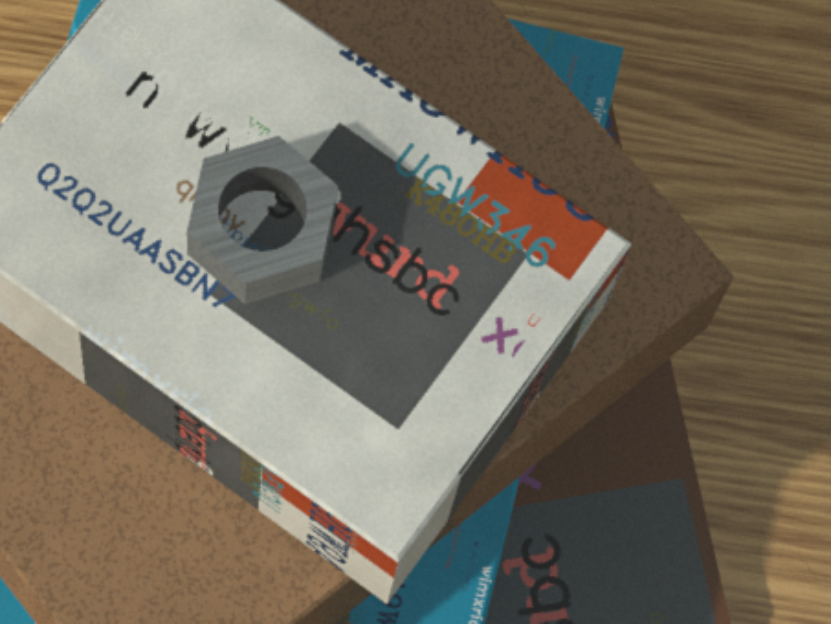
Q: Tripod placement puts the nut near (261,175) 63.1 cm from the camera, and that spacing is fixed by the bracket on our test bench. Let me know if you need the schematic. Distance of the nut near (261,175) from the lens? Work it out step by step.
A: Distance from the camera = 63.1 cm, as given
Answer: 63.1 cm
